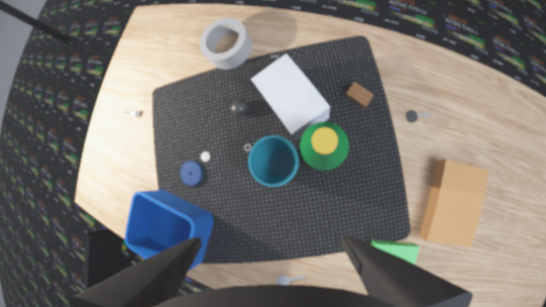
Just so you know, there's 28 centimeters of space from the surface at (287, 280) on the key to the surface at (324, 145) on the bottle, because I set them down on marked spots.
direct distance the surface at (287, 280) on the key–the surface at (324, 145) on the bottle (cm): 28
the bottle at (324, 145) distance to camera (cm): 25.2
